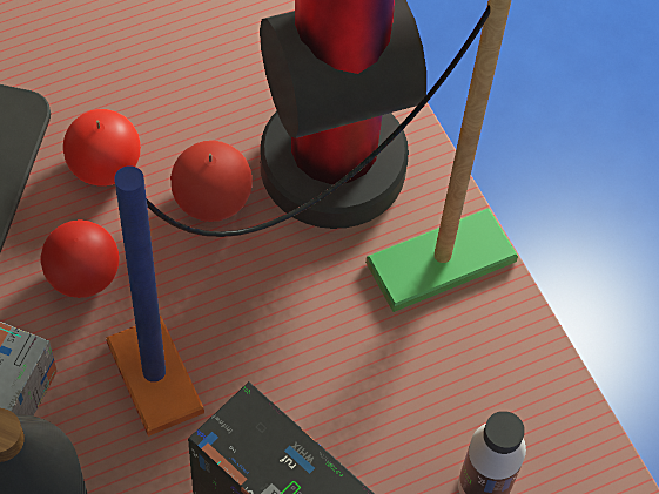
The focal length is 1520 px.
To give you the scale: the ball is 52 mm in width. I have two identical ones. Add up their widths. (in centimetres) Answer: 10.4 cm
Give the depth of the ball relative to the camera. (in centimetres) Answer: Roughly 103.3 cm
